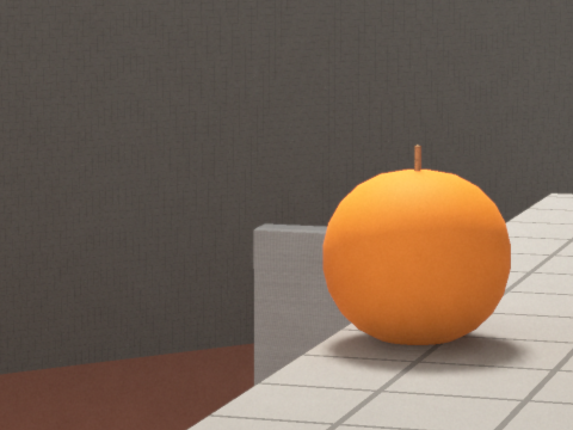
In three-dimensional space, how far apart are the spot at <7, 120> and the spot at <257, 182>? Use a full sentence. The Euclidean distance from the spot at <7, 120> to the spot at <257, 182> measures 59 centimeters.
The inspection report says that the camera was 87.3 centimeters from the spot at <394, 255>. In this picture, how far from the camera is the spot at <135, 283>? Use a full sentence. Seen from the camera, the spot at <135, 283> lies at a depth of 462.2 centimeters.
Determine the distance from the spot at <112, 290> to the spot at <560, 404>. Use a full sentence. The spot at <112, 290> and the spot at <560, 404> are 382.2 centimeters apart.
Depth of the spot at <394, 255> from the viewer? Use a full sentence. The camera sees the spot at <394, 255> at a depth of 87.3 centimeters.
